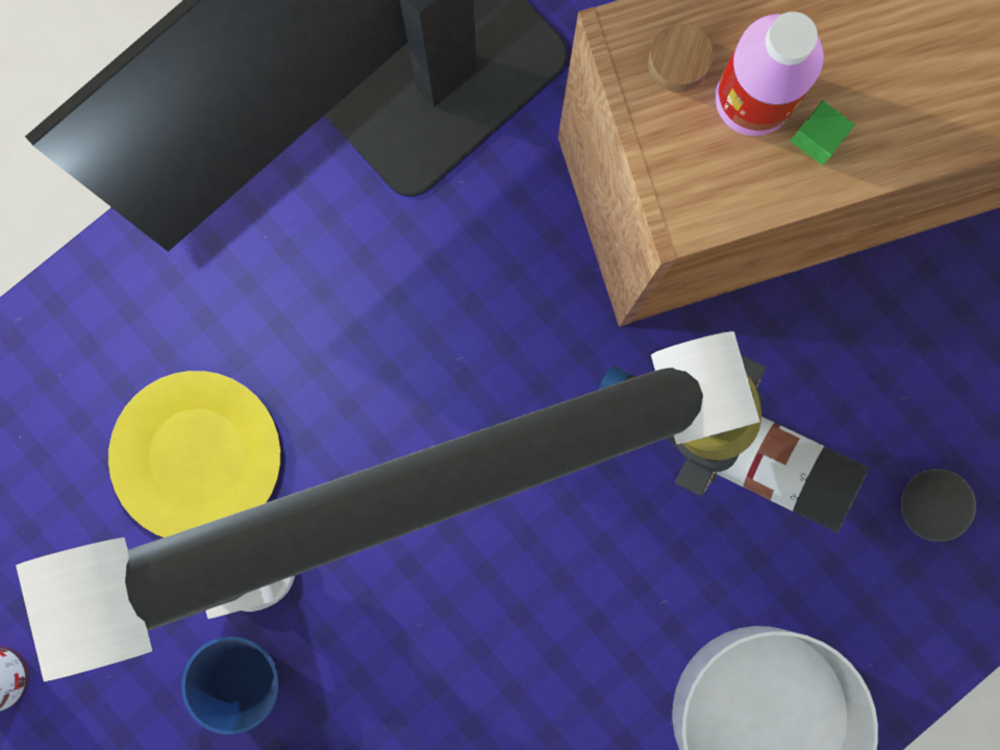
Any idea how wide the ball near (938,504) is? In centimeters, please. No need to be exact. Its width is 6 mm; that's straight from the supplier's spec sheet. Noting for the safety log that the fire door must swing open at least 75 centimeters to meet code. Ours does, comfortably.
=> That 6 mm doesn't fit this picture. I'd estimate 6 centimeters.
